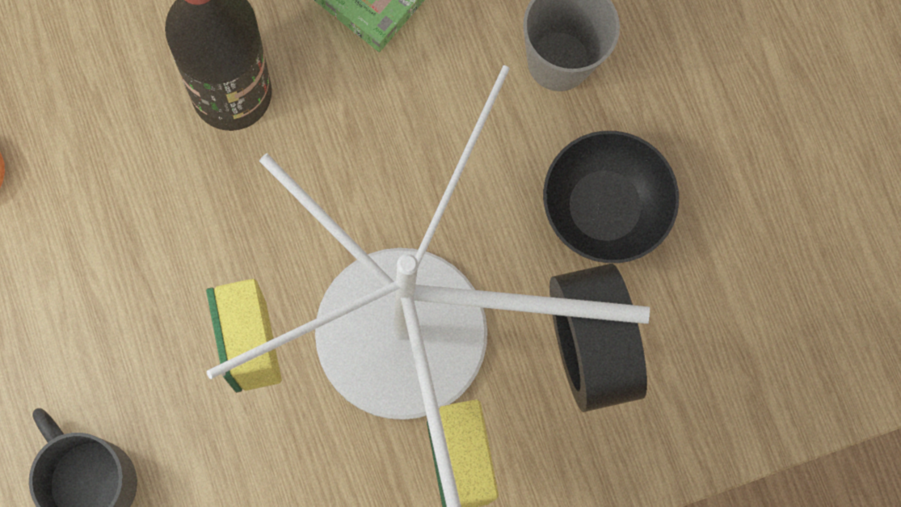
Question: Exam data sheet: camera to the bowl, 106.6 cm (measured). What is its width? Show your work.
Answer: Depth = 106.6 cm (from the question)
Edges: (563, 148), (659, 245)
Span in pixels = √((659 − 563)² + (245 − 148)²) = 136 px
Focal length ≈ 1610 px
Actual span = depth × span in pixels / focal length = 106.6 × 136 / 1610 = 9.0 cm
